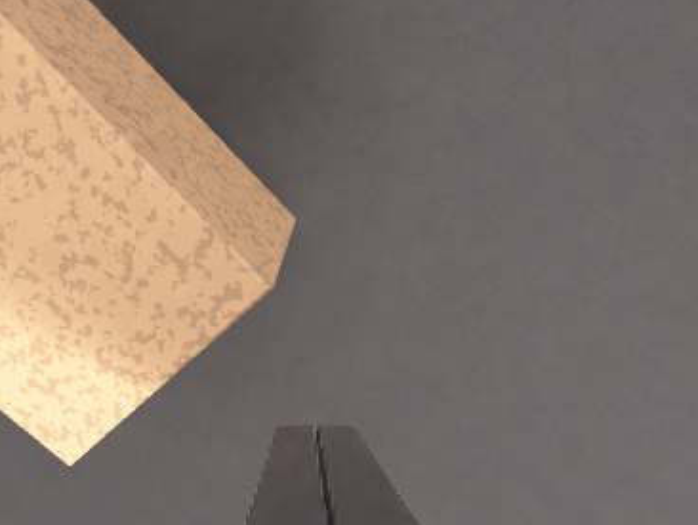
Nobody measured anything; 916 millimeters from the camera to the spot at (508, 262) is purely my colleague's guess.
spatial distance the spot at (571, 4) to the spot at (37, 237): 134 millimeters
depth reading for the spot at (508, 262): 155 millimeters
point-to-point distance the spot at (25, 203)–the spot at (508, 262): 126 millimeters
